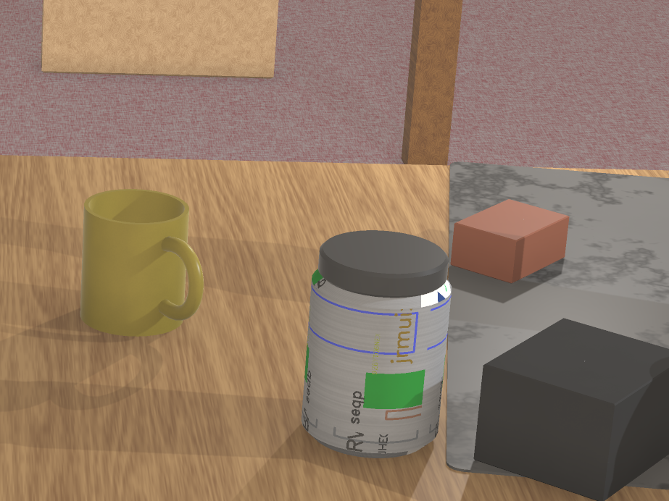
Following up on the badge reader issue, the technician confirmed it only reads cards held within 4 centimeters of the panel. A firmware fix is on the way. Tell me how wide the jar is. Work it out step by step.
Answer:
Distance from the camera: about 146.4 cm
Endpoints: (307, 338), (445, 350)
Apparent span = sqrt((445 - 307)^2 + (350 - 338)^2) = 139 px
Focal length: about 2480 px
Physical span = distance from the camera * apparent span / focal length = 146.4 * 139 / 2480 = 8.2 cm
